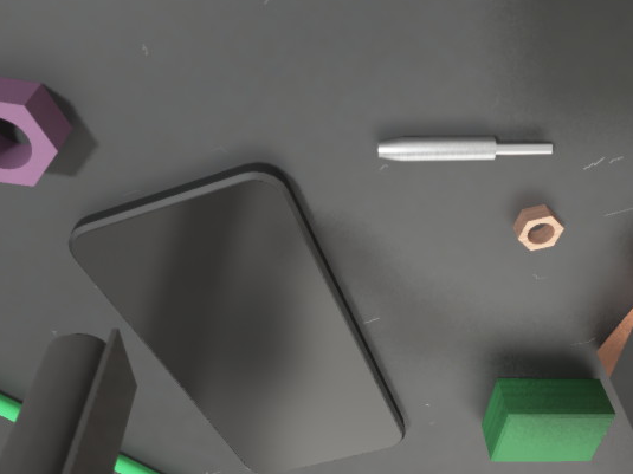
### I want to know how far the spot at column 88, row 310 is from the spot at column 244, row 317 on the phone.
approx. 58mm

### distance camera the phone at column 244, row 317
approx. 218mm

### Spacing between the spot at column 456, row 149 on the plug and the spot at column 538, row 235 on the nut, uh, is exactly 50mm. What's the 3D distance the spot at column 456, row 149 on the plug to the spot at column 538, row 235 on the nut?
50mm

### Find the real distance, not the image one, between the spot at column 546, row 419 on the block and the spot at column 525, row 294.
approx. 55mm

